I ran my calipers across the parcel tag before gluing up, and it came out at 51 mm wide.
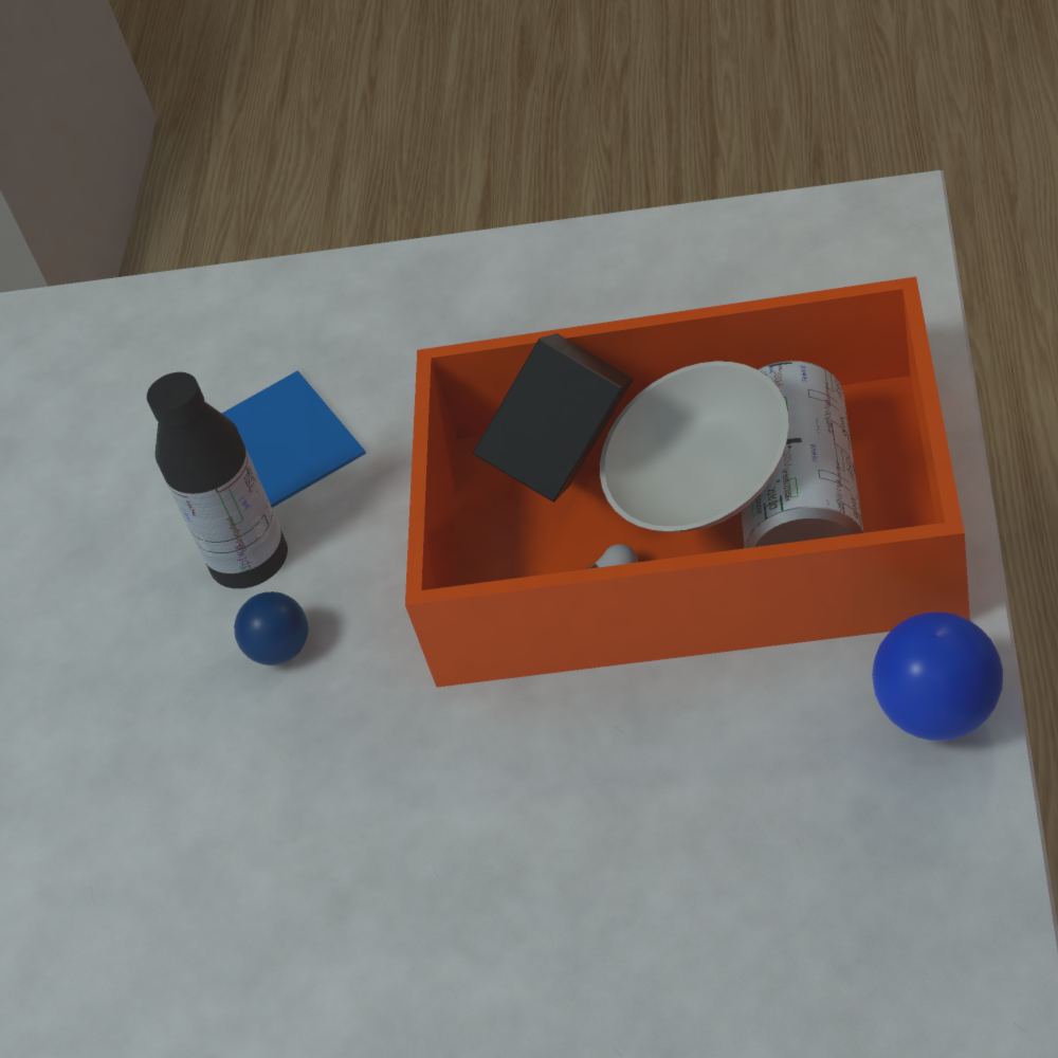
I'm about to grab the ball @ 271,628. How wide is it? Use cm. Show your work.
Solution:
Distance from the camera ≈ 119.9 cm
Edges: (245, 603), (297, 654)
Apparent span = √((297 − 245)² + (654 − 603)²) = 73 px
Focal length ≈ 2090 px
Physical span = distance from the camera × apparent span / focal length = 119.9 × 73 / 2090 = 4.2 cm
